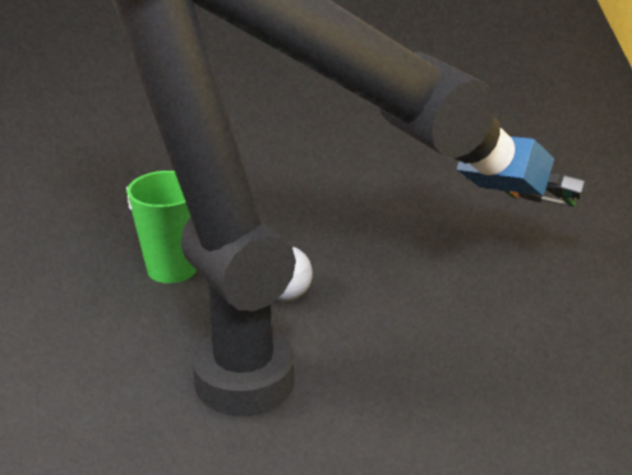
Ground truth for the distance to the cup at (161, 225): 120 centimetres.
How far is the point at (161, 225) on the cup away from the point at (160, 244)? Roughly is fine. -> I get 3 centimetres.
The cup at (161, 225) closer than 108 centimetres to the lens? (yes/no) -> no
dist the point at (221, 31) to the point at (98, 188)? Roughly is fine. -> It comes to 66 centimetres.
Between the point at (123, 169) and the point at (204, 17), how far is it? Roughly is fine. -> Straight line: 68 centimetres.
